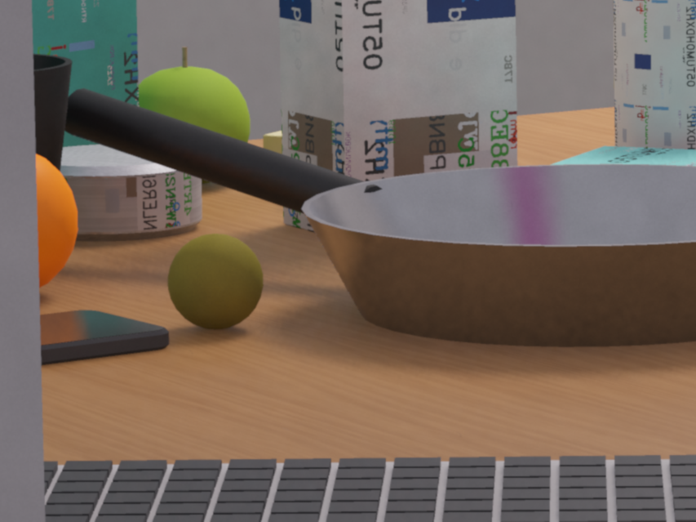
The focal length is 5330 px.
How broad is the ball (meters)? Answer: 0.04 metres.
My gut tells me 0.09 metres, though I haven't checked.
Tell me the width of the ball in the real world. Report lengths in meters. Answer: 0.04 metres.
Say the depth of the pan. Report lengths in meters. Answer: 2.35 metres.
